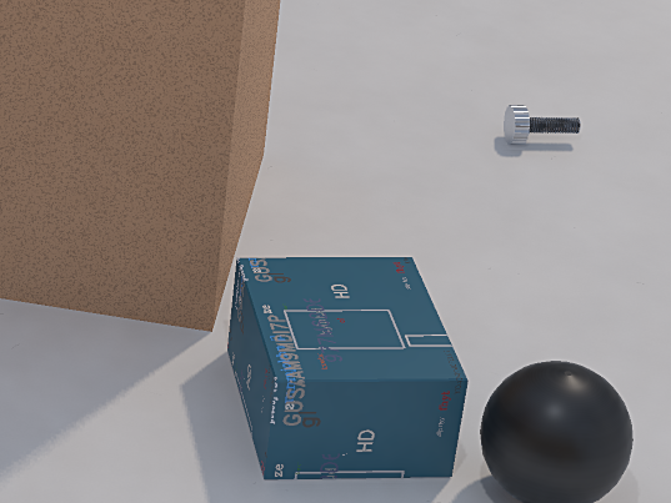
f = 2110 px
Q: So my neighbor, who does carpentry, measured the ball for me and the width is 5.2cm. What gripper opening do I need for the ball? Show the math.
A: True span = 5.2 cm (given)
So the width is 5.2 cm.
